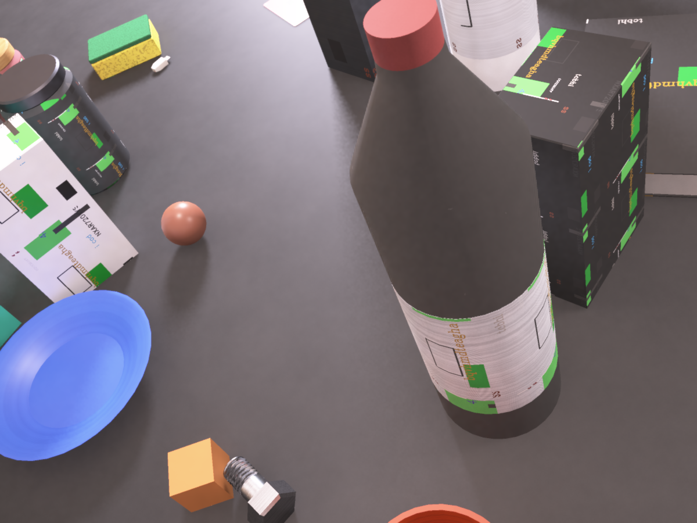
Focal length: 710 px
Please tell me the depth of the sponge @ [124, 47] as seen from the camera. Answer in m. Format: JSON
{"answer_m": 0.912}
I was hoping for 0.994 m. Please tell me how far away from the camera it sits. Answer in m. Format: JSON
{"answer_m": 0.912}
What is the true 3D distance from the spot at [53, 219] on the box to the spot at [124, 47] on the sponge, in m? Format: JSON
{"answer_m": 0.369}
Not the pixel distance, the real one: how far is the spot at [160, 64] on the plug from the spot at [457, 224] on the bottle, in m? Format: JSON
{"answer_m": 0.702}
